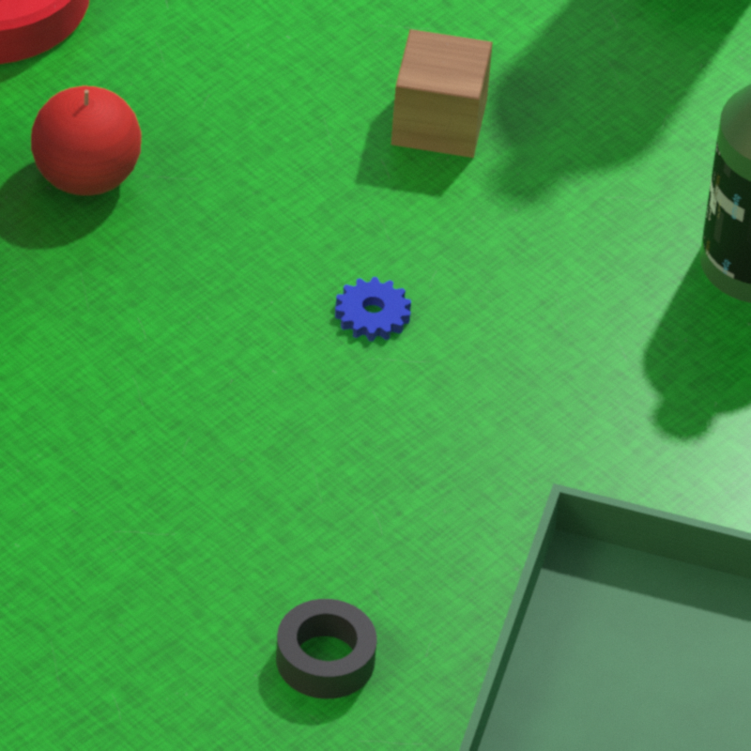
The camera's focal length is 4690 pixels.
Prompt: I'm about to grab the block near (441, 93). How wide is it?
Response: 5 centimeters.

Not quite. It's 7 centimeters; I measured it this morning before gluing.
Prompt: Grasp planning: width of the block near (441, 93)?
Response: 7 centimeters.

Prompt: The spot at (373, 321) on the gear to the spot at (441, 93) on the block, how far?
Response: 20 centimeters.

